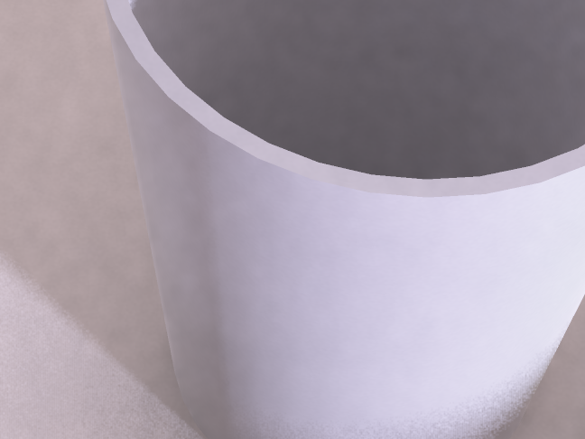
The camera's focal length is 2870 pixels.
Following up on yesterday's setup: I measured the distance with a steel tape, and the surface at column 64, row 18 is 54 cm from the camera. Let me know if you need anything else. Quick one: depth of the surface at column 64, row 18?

54 cm

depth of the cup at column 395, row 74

49 cm

